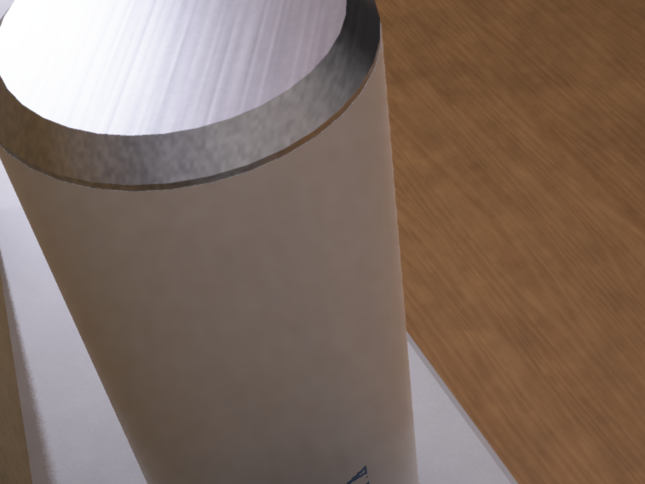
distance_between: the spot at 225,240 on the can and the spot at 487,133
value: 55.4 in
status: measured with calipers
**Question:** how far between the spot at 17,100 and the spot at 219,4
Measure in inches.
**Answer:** 1.1

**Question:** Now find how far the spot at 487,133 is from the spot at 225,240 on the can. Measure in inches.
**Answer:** 55.4

